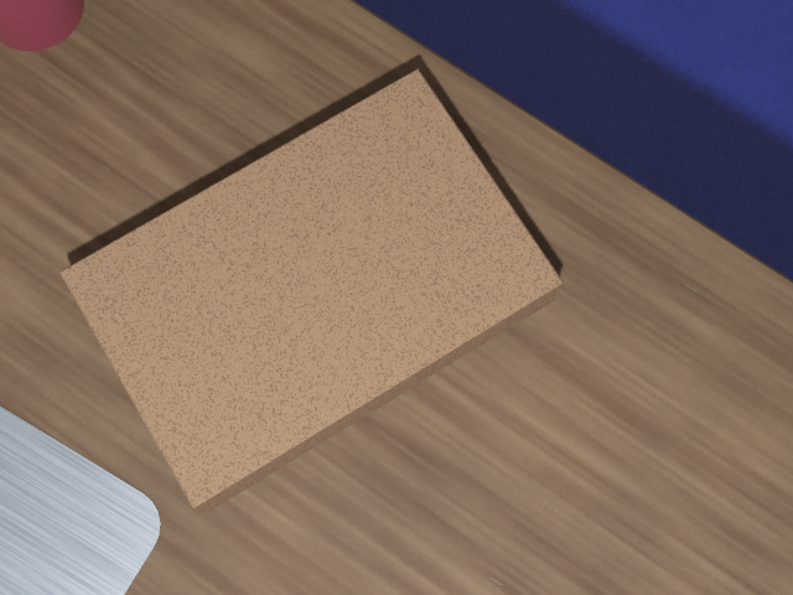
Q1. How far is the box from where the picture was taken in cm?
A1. ~48.1 centimeters.

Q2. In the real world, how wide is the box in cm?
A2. ~11.6 centimeters.

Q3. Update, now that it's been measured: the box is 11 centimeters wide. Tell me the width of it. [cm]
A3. 11 centimeters.

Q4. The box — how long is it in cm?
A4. ~16.4 centimeters.

